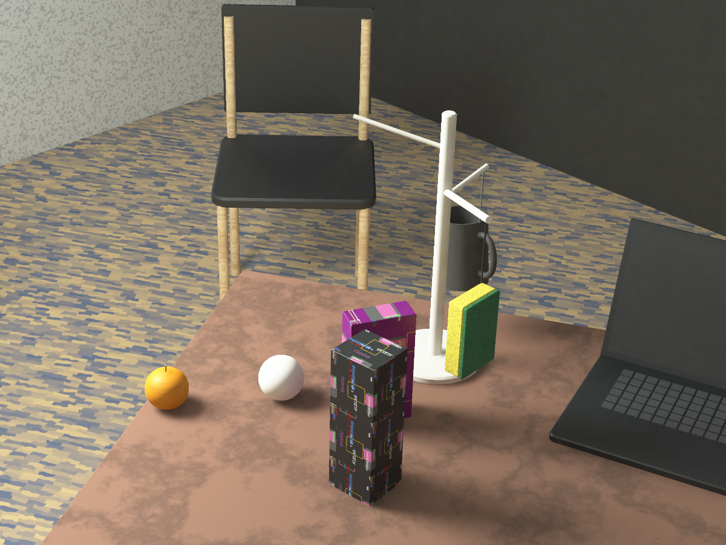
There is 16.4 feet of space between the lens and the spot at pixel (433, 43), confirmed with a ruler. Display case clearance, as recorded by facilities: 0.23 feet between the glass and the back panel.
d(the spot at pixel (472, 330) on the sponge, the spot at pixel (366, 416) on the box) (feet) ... 0.7
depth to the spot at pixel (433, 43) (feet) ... 16.4
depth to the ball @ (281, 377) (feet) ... 6.3
